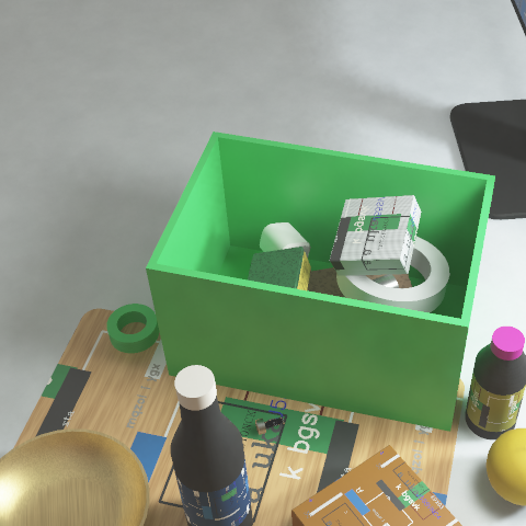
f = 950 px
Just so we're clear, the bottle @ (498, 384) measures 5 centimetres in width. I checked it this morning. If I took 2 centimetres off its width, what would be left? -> 3 centimetres
